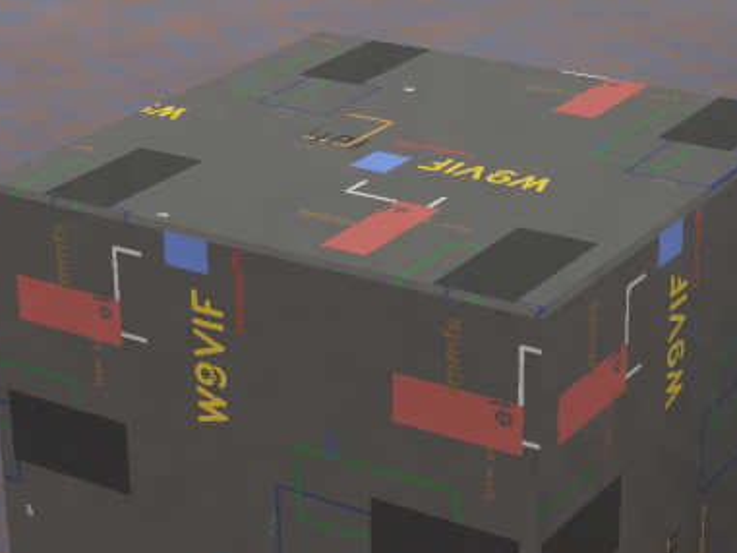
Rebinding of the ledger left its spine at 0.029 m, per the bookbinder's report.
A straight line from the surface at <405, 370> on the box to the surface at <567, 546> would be 0.03 m long.
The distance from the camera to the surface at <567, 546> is 0.26 m.
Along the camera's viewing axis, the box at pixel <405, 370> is 0.25 m out.
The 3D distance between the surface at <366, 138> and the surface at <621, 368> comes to 0.06 m.
